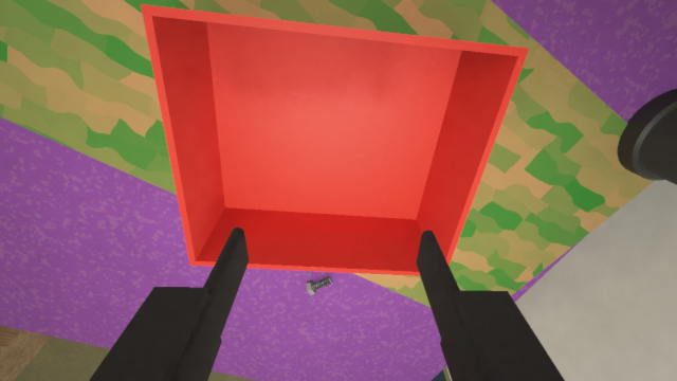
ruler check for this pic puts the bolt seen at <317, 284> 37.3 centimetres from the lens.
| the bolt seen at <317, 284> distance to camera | 37.3 centimetres |
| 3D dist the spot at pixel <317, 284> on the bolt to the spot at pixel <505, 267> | 24.2 centimetres |
